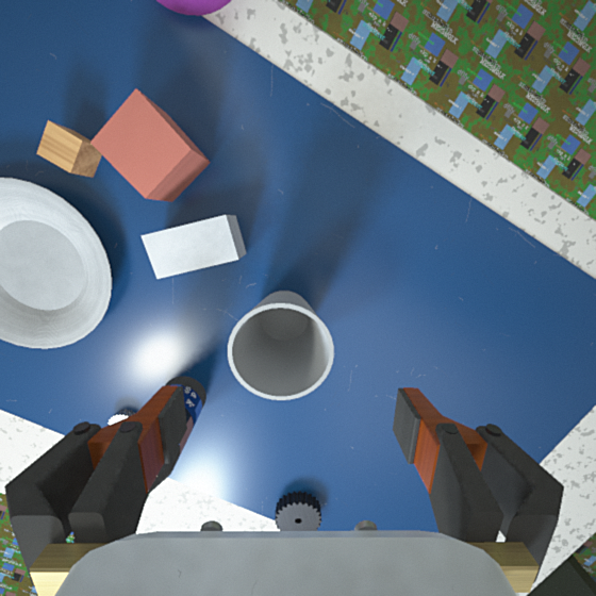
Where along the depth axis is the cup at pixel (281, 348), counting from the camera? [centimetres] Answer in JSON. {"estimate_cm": 26.2}
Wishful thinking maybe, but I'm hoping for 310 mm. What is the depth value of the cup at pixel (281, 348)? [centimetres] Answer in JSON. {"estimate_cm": 26.2}
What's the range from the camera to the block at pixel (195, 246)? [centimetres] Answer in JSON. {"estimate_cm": 21.6}
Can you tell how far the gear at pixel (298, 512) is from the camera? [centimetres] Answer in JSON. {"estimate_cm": 31.8}
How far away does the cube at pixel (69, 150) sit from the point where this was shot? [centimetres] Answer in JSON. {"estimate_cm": 20.9}
